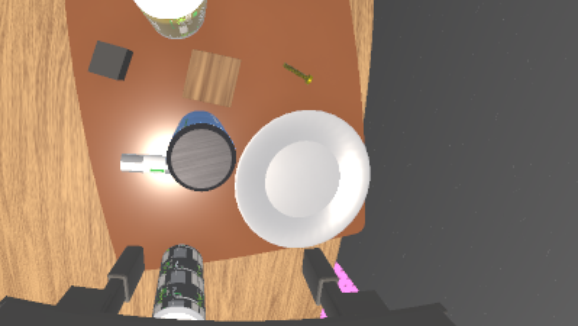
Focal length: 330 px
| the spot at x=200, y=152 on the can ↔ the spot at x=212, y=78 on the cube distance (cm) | 10.3 |
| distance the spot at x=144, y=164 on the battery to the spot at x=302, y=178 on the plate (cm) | 18.7 |
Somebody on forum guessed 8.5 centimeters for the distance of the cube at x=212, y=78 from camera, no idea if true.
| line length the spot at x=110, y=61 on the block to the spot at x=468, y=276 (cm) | 67.3 |
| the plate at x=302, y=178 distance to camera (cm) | 40.3 |
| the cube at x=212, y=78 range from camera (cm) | 30.5 |
